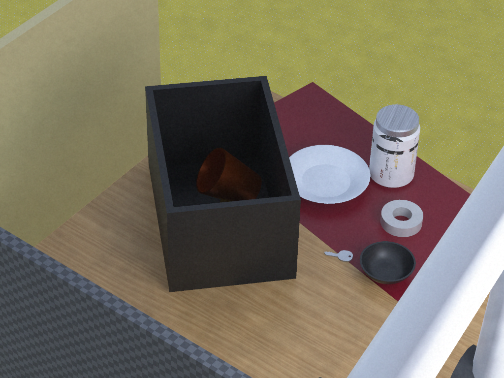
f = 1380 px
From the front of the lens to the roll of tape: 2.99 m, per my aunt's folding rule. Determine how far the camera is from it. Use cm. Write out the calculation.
Depth ≈ 299.0 cm (given)
So the depth is 299.0 cm.
